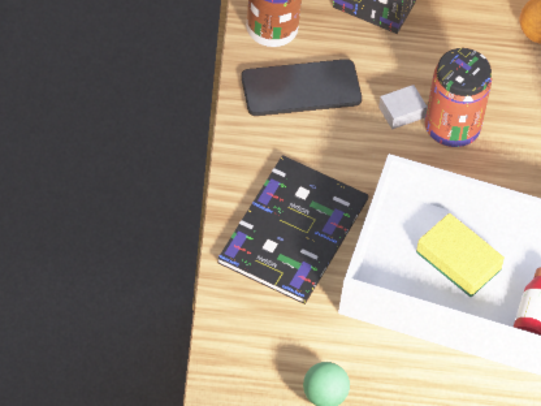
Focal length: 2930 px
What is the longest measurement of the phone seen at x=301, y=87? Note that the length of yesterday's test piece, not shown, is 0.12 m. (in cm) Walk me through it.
Depth ≈ 383.0 cm
Endpoints: (245, 93), (357, 81)
Size in the image = sqrt((357 - 245)^2 + (93 - 81)^2) = 113 px
Actual size = depth * size in the image / focal length = 383.0 * 113 / 2930 = 14.8 cm
